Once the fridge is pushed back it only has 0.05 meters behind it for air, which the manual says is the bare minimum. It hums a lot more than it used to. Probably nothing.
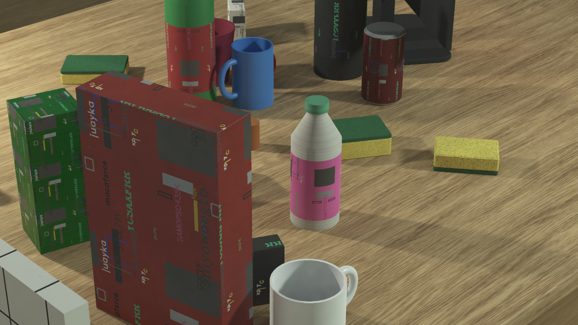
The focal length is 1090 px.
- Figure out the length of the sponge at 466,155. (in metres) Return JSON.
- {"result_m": 0.09}
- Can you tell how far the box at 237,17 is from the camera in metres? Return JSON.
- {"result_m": 1.94}
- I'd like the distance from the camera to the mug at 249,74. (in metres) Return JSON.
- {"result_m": 1.71}
